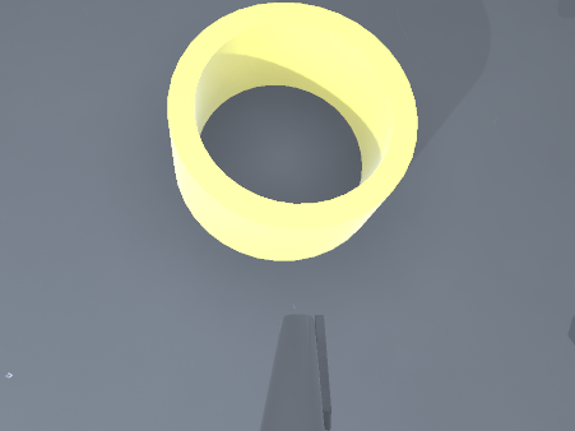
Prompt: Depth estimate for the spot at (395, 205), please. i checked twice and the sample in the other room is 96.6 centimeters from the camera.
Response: 26.5 centimeters

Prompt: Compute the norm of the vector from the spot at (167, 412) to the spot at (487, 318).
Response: 14.1 centimeters

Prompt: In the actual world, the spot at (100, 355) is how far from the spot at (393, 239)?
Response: 13.2 centimeters

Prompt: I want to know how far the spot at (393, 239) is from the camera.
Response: 26 centimeters

